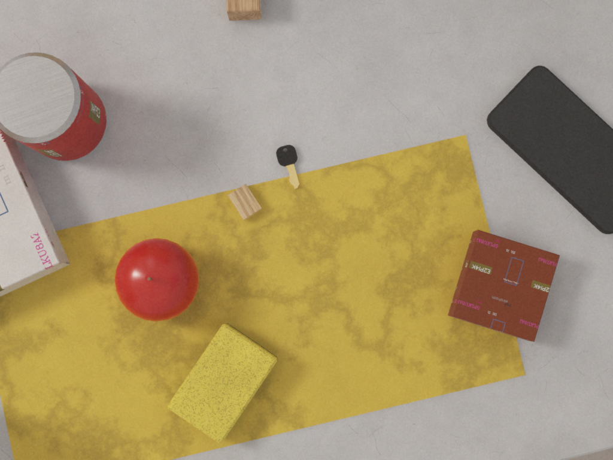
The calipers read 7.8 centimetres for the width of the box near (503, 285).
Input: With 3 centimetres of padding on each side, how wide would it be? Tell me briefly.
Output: Going by the figure you gave, it's 13.8 centimetres.
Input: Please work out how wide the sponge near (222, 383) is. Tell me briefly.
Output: 5.7 centimetres
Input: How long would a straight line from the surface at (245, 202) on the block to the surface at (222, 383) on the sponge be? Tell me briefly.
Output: It comes to 16.1 centimetres.
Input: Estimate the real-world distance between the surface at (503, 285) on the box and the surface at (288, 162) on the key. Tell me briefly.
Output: 22 centimetres
